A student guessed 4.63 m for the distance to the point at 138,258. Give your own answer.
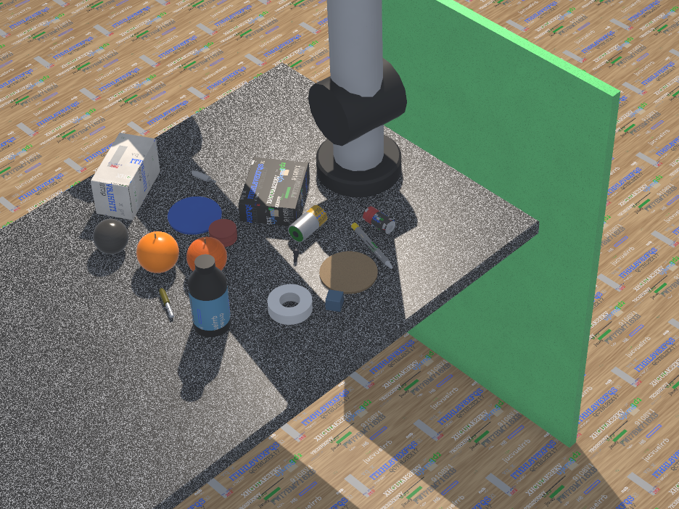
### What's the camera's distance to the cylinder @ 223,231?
2.47 m

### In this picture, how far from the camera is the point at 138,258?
2.41 m

